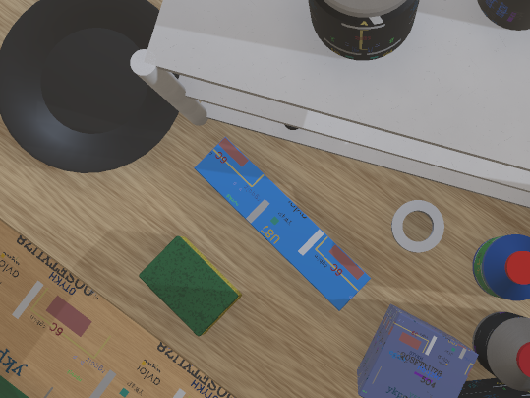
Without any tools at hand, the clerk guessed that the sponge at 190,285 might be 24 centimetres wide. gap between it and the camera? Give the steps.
Actual size ≈ 5.9 cm
Edges: (168, 307), (211, 264)
Apparent size = √((211 - 168)² + (307 - 264)²) = 61 px
Focal length ≈ 990 px
Distance = focal length · actual size / apparent size = 990 · 5.9 / 61 = 95.8 cm
